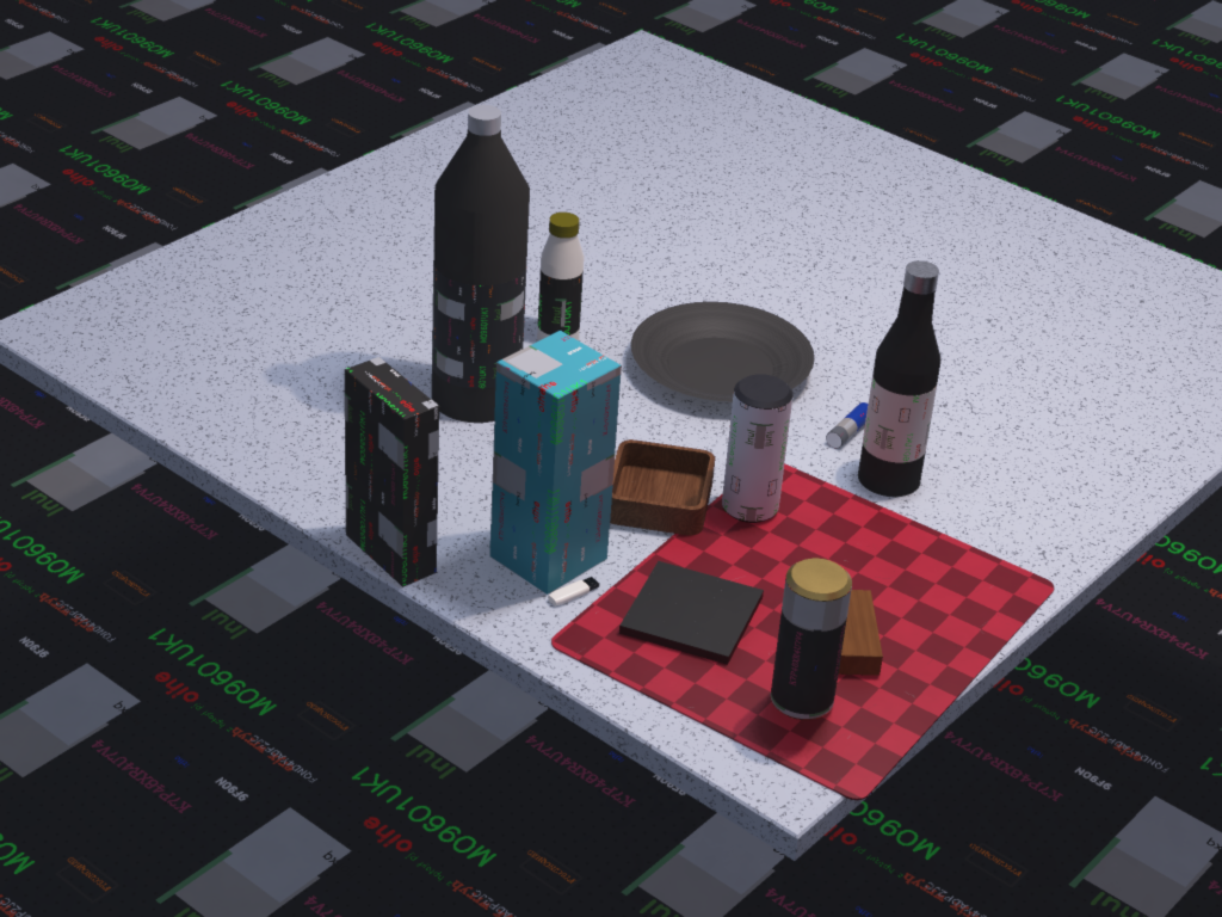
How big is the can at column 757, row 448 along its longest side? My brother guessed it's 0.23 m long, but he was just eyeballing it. 0.14 m end to end.
